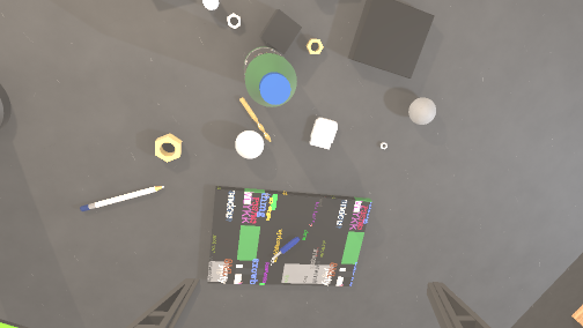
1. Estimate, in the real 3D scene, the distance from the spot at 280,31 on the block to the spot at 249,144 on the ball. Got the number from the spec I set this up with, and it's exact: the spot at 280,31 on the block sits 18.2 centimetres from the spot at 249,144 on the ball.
Using the given value, 18.2 centimetres.
